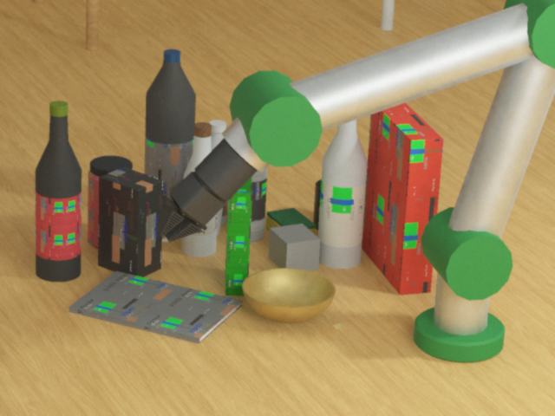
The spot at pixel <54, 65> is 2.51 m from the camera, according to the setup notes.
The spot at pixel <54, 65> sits 2.51 m from the camera.
